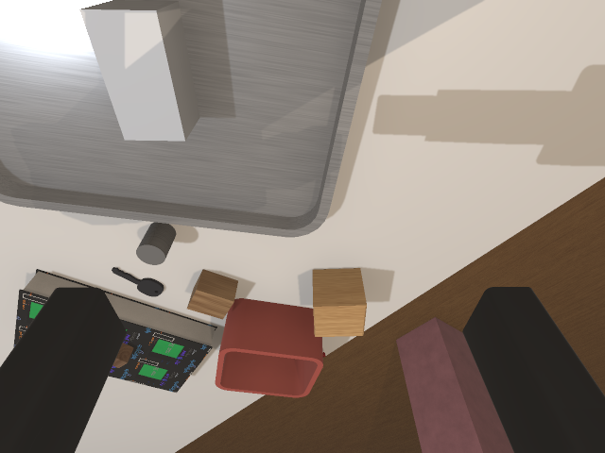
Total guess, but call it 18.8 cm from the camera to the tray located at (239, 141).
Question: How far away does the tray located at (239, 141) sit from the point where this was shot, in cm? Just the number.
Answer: 23.3

